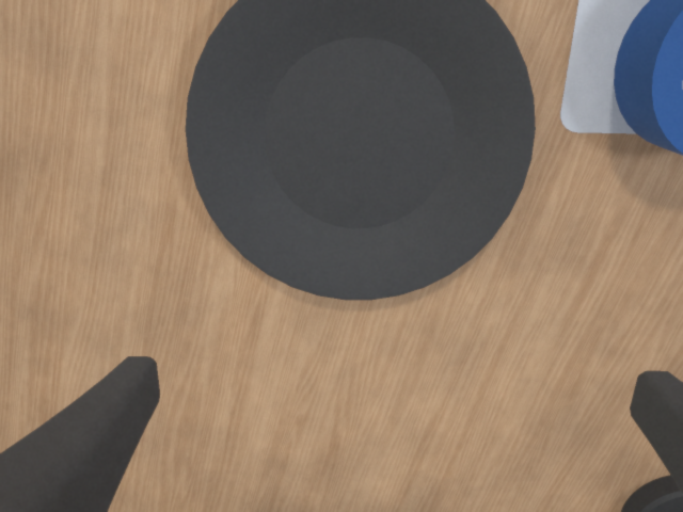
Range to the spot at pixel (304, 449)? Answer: 0.471m
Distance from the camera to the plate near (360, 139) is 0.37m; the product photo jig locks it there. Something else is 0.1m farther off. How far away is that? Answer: 0.47m
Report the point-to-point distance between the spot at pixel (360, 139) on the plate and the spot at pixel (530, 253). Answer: 0.149m
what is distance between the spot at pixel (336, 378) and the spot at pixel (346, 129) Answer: 0.196m
